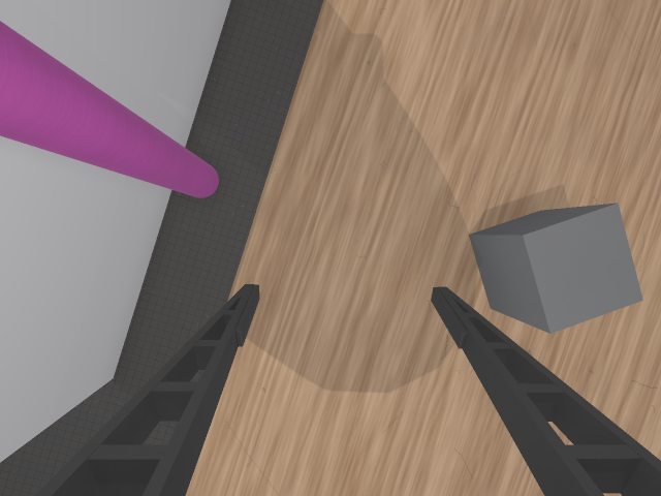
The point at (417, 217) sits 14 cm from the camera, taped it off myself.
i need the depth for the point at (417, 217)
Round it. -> 14 cm
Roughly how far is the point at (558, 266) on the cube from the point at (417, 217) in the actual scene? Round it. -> 5 cm
